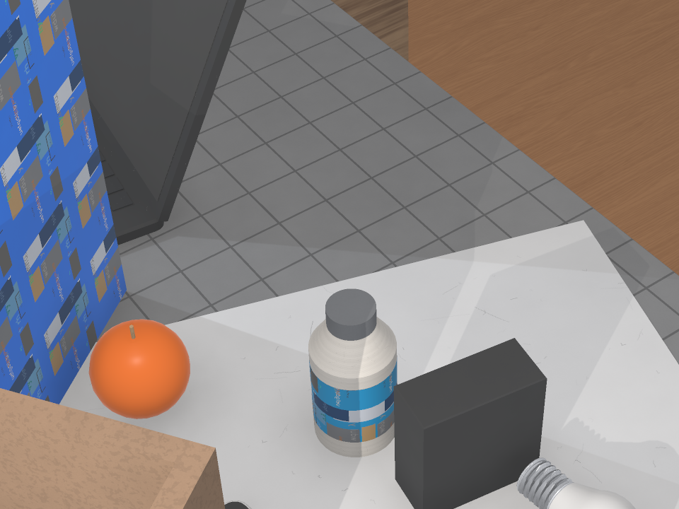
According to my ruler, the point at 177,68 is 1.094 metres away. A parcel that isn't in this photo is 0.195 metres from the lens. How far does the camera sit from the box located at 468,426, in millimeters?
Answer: 874 mm.
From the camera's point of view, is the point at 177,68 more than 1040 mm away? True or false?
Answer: True.
